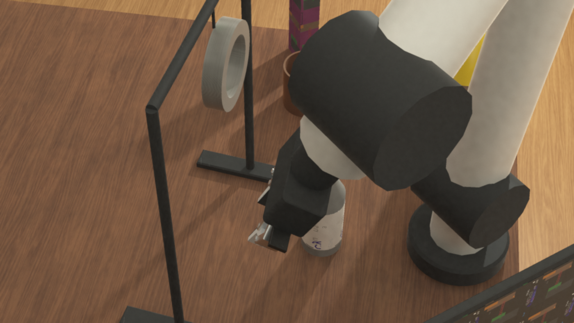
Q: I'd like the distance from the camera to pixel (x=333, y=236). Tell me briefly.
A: That's 51in.
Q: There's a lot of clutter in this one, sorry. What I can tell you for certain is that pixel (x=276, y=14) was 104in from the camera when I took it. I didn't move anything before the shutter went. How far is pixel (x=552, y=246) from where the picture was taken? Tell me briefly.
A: It's 83in away.
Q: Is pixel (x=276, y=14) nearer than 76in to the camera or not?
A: No
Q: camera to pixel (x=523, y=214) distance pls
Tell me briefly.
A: That's 85in.
